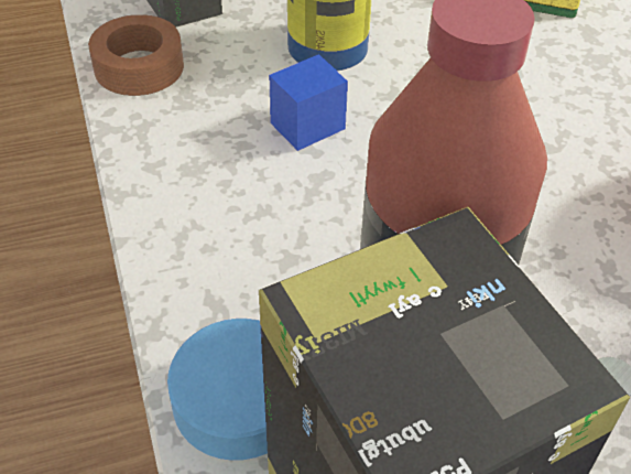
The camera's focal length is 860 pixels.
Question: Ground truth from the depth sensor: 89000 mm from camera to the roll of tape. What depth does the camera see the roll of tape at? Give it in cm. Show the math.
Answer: 89000 mm can't be right, so I'll go by the picture.
Real size ≈ 5.0 cm
Edge pixels: (92, 62), (181, 47)
Size in pixels = √((181 − 92)² + (62 − 47)²) = 90 px
Depth = focal length × real size ÷ size in pixels = 860 × 5.0 ÷ 90 = 47.8 cm
